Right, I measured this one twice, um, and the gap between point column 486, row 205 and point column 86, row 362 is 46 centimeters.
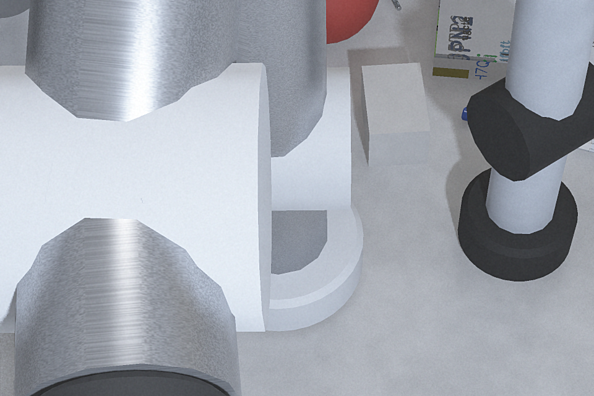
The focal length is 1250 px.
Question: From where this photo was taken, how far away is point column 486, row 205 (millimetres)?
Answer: About 721 millimeters

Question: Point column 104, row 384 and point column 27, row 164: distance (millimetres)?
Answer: About 61 millimeters

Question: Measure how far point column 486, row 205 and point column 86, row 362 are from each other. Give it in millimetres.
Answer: 460 millimeters

